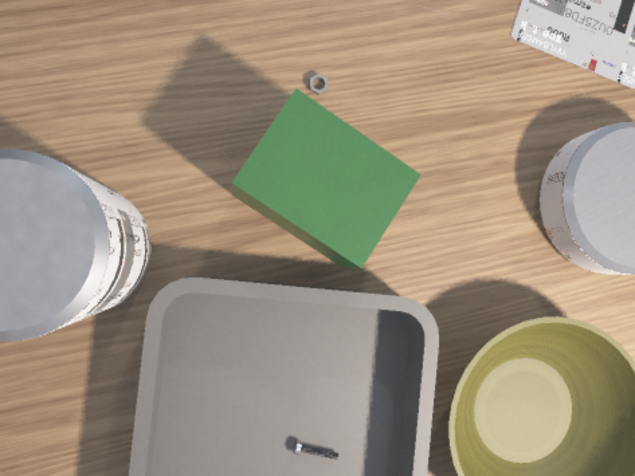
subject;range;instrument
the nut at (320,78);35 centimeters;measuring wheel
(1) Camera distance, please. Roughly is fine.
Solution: 35 centimeters
